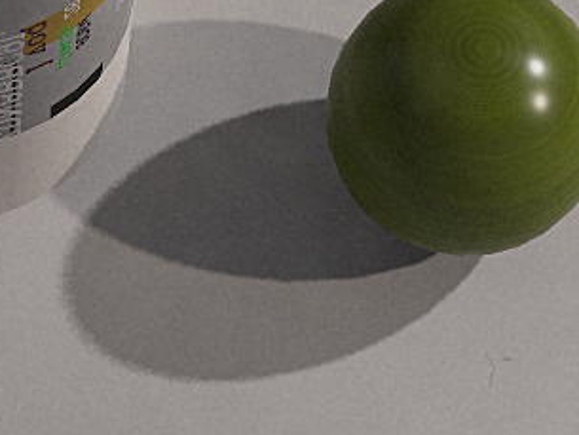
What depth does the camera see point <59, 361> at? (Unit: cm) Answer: 96.9 centimeters from the camera.
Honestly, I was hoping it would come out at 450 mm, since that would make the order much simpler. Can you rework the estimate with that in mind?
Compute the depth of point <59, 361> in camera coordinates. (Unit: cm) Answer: Point <59, 361> sits about 96.9 centimeters away.
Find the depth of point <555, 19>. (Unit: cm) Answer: The depth is 95.2 centimeters.
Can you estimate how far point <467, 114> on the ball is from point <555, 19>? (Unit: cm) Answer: That's roughly 3.5 centimeters.
